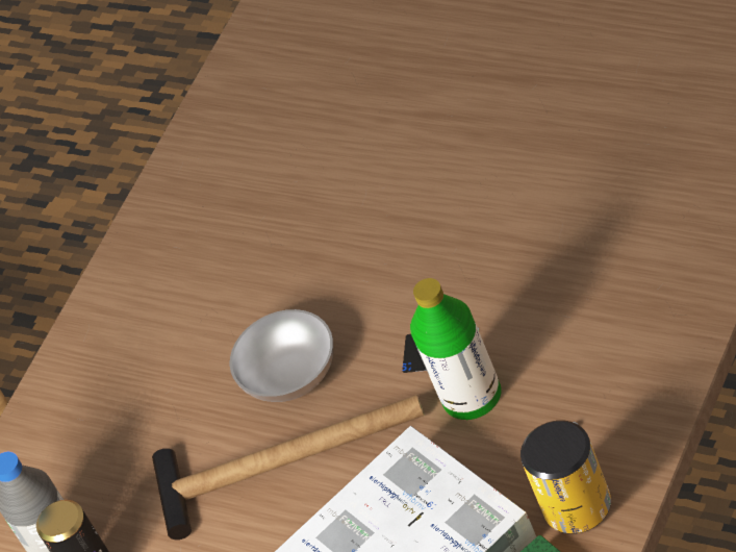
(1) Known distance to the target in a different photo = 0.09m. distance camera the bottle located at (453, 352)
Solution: 2.99m
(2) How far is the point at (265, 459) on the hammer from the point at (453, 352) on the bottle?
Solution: 0.26m
